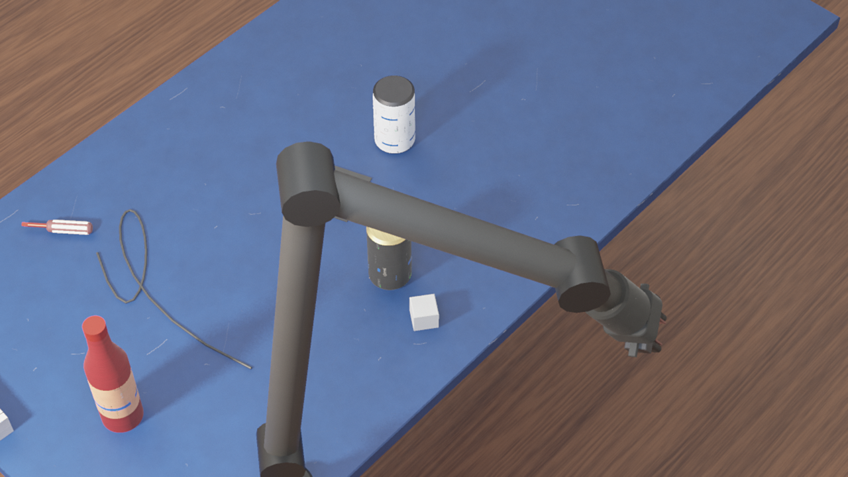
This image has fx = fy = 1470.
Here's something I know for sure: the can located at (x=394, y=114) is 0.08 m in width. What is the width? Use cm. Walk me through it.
Physical size = 8.0 cm (as stated)
There's nothing to calculate: the width is 8.0 cm.
